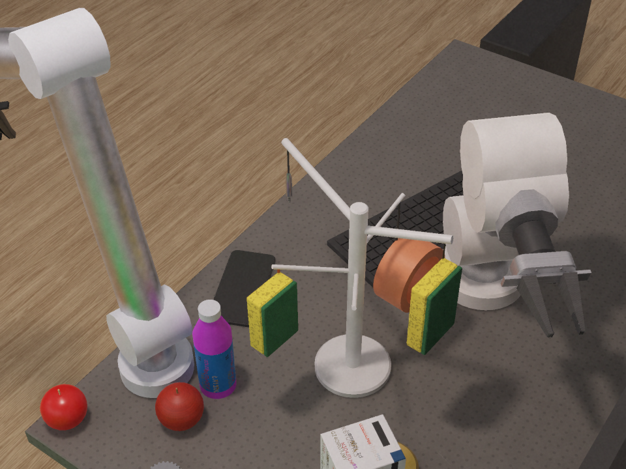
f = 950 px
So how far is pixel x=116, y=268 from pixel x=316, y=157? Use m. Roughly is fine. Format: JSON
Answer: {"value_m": 1.62}
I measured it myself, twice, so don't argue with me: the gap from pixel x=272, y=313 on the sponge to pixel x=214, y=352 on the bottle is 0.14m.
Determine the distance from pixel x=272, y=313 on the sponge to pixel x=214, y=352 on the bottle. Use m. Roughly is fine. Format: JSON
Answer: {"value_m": 0.14}
